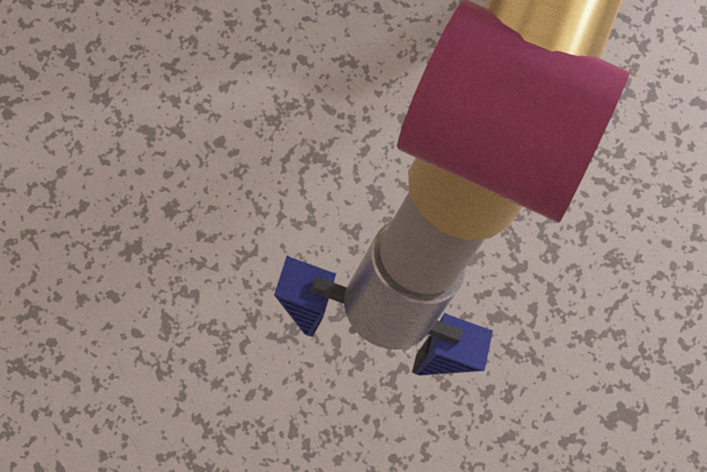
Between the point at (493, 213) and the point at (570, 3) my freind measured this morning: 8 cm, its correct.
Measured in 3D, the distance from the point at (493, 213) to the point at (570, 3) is 8 cm.
